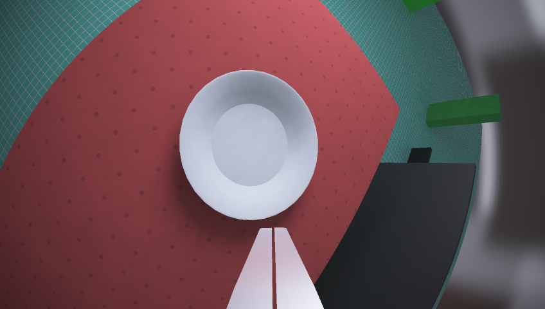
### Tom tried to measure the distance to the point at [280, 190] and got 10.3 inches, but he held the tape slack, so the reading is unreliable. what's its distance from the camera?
13.1 inches.

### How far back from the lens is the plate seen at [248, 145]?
12.6 inches.

